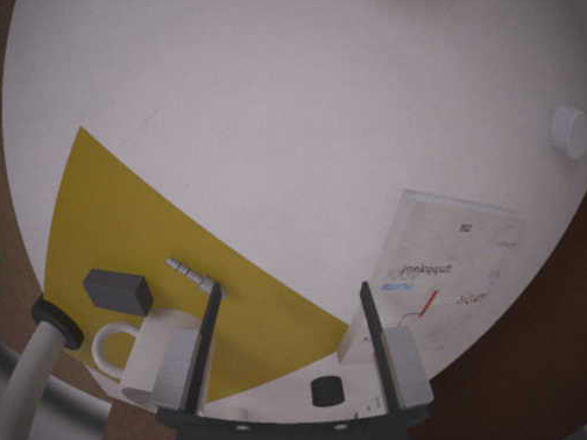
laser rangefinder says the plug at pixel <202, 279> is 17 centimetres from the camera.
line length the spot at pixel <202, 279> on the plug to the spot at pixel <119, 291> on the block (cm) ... 7.1
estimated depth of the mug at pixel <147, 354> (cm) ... 15.5
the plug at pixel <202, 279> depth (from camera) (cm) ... 17
